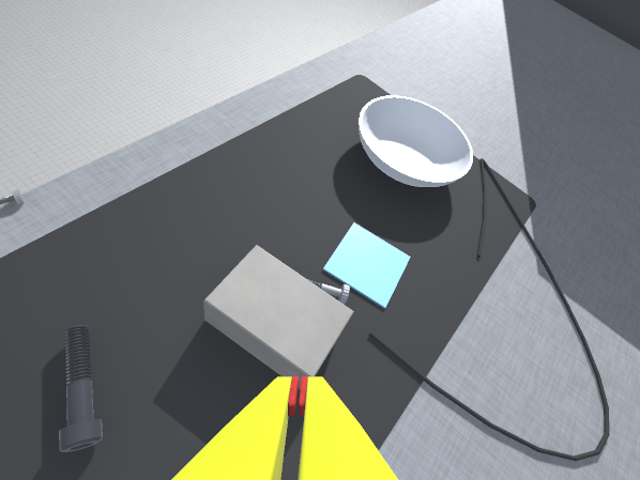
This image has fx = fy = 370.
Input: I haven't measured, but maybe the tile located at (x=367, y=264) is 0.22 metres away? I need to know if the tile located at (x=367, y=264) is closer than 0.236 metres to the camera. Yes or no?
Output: no
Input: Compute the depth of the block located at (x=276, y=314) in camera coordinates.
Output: roughly 0.225 metres
